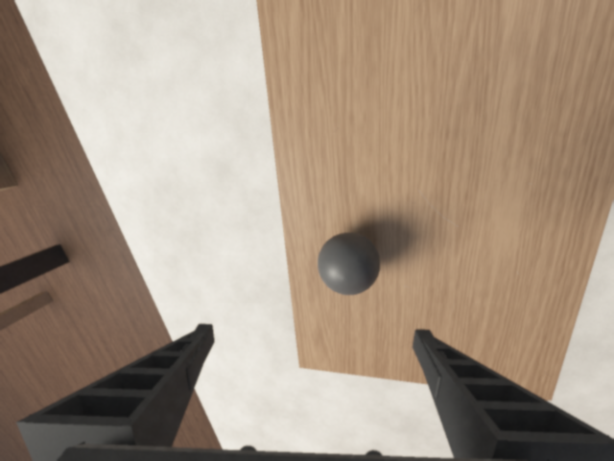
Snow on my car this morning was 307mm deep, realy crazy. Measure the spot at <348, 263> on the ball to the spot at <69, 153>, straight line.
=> 1414mm
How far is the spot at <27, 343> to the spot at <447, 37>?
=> 2548mm
